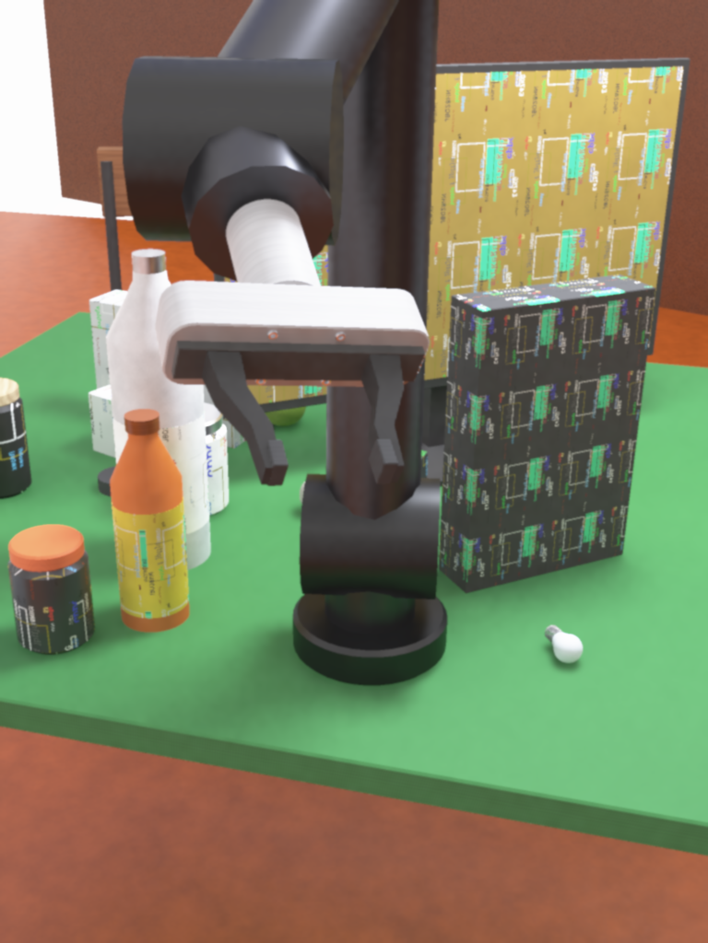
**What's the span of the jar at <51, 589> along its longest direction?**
11.1 centimeters.

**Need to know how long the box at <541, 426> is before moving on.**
28.8 centimeters.

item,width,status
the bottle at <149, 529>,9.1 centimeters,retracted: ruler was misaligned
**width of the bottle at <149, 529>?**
6.2 centimeters.

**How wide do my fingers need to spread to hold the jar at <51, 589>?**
6.7 centimeters.

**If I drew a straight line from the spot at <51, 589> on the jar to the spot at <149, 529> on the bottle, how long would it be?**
9.7 centimeters.

